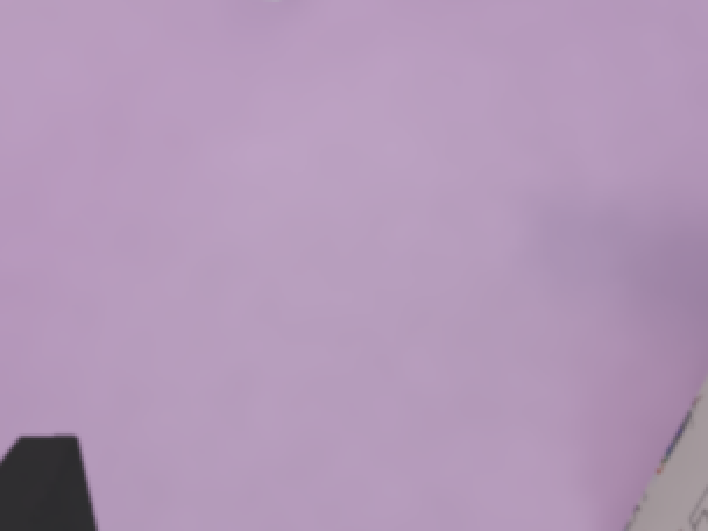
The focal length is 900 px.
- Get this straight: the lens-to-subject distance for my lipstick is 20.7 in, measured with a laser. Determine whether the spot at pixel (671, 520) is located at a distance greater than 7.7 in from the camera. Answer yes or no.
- yes
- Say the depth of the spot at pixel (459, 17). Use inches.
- 9 in
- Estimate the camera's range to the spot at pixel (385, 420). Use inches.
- 11.6 in
